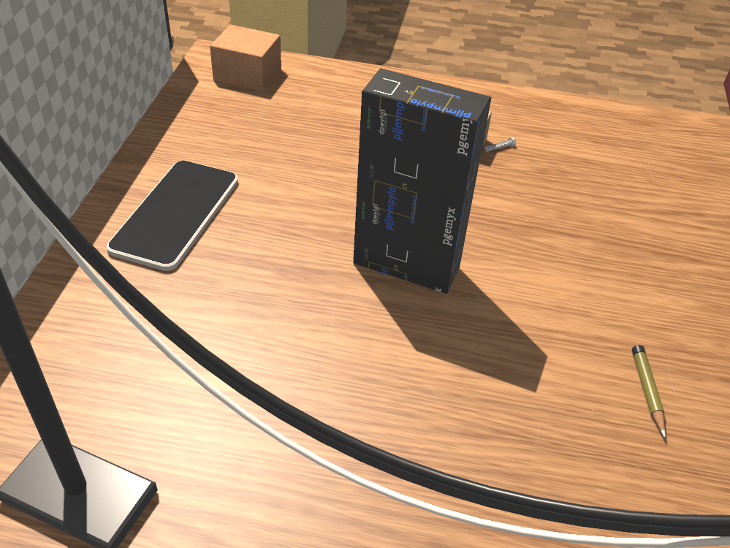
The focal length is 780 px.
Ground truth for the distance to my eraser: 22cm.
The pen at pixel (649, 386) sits 63.2cm from the camera.
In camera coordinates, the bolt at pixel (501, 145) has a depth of 86.1cm.
